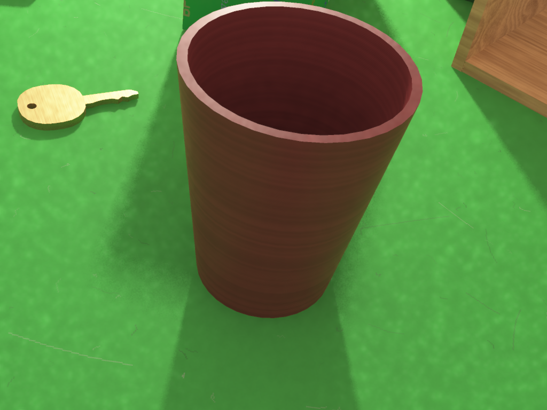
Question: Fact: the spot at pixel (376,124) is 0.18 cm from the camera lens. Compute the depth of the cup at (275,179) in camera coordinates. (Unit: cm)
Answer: roughly 18.9 cm

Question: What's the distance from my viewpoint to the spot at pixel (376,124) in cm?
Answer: That 0.18 cm doesn't fit this picture. I'd estimate 22.6 cm.

